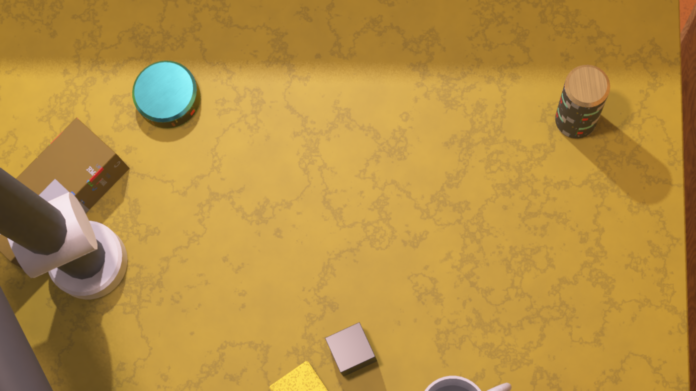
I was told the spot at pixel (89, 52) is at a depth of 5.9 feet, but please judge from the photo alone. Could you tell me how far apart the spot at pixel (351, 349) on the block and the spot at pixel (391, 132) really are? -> 1 foot.
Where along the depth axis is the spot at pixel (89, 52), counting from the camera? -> 5.3 feet.
